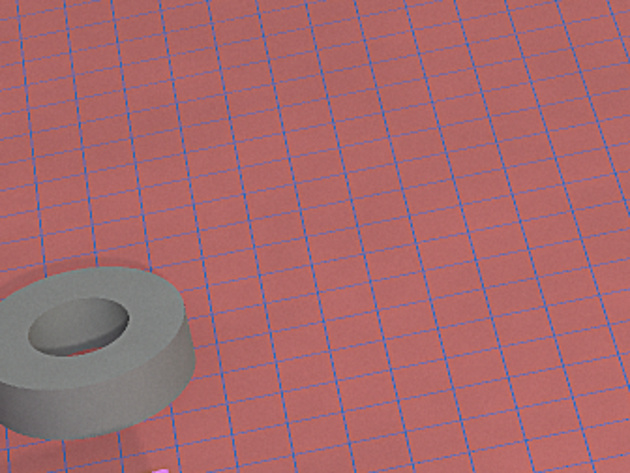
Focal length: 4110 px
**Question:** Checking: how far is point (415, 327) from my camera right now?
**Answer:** ~1.28 m

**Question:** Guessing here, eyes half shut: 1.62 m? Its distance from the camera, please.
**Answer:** ~1.28 m

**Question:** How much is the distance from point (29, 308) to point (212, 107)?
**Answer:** ~0.15 m

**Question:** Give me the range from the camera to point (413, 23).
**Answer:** ~1.44 m

